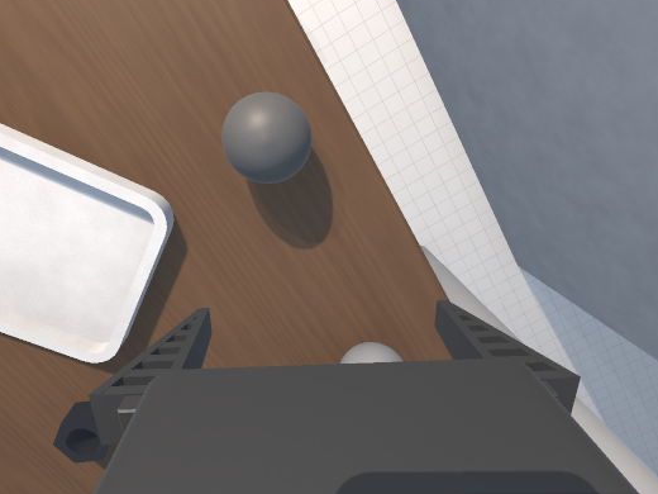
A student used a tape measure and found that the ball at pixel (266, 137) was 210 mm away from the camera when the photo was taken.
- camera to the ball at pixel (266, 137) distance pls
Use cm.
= 21
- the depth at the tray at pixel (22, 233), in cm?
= 26.4
